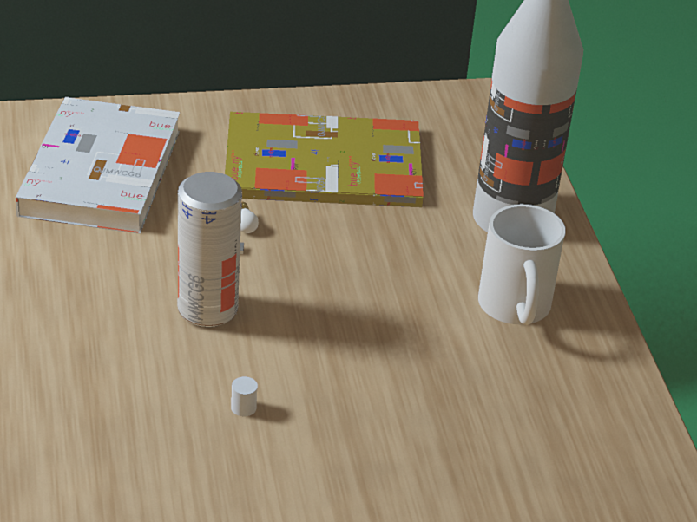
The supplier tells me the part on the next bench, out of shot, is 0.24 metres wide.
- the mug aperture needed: 0.06 metres
